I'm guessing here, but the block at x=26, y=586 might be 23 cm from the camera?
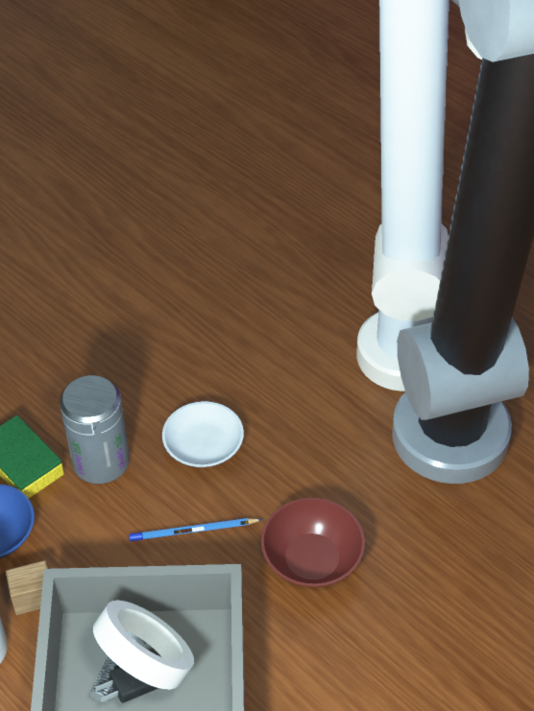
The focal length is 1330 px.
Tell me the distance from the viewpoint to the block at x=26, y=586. Around 138 cm.
